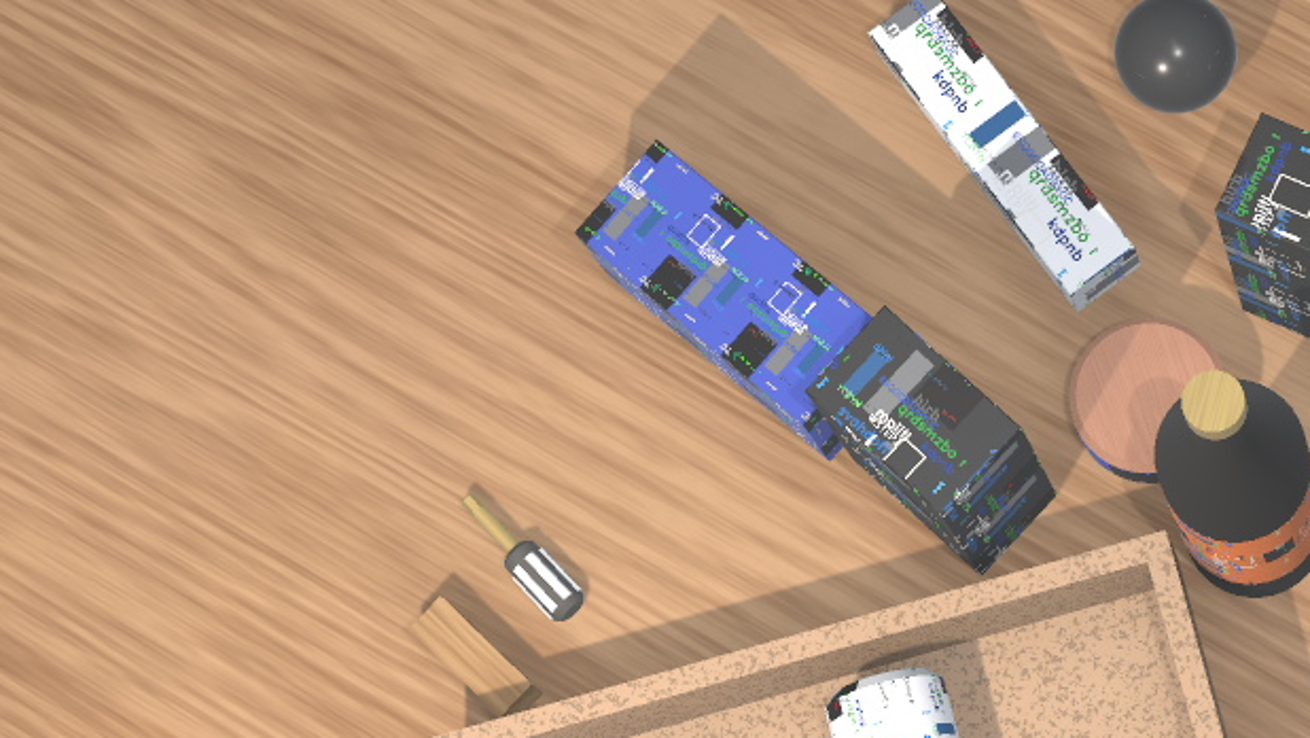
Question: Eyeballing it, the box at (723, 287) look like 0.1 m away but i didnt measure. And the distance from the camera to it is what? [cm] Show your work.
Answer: Physical span ~ 15.3 cm
Endpoints: (613, 190), (826, 368)
Span in pixels = sqrt((826 - 613)**2 + (368 - 190)**2) = 278 px
Focal length ~ 4580 px
Depth = focal length * physical span / span in pixels = 4580 * 15.3 / 278 = 252.1 cm
